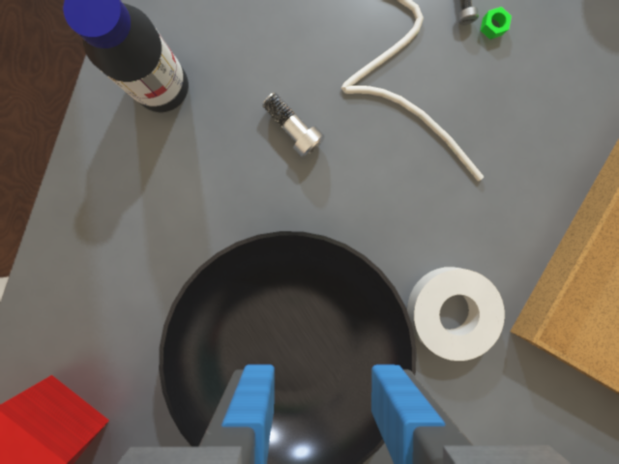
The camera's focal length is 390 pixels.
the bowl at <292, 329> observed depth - 31.2 centimeters.
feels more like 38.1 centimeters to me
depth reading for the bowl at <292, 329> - 31.2 centimeters.
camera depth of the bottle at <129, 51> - 22.9 centimeters.
